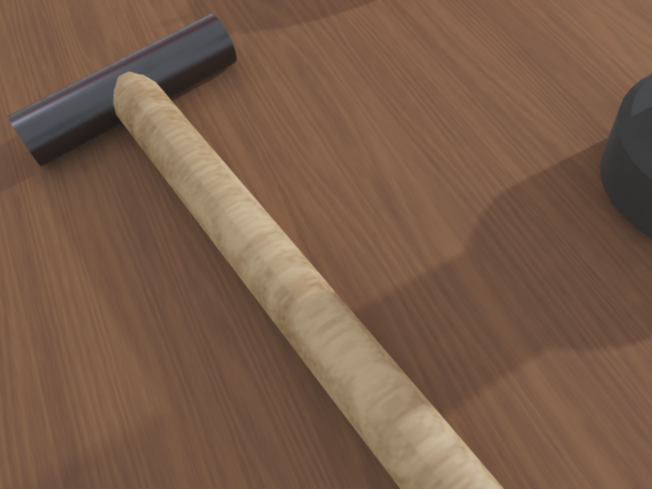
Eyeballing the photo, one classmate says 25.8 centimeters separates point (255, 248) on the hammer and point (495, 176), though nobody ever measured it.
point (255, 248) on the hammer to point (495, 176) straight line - 11.2 centimeters
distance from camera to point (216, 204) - 25.4 centimeters
